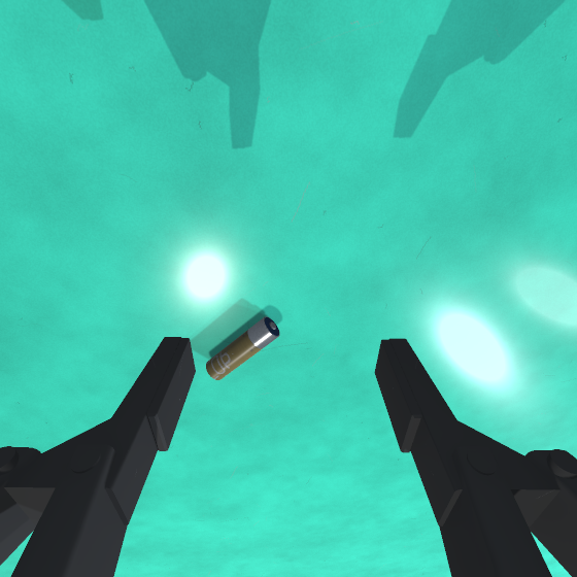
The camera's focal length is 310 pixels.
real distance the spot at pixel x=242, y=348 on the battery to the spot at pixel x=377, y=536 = 369 mm
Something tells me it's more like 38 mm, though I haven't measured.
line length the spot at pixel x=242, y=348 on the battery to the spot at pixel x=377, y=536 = 369 mm
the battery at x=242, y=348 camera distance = 180 mm
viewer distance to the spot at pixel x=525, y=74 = 130 mm
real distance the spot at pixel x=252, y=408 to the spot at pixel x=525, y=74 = 242 mm
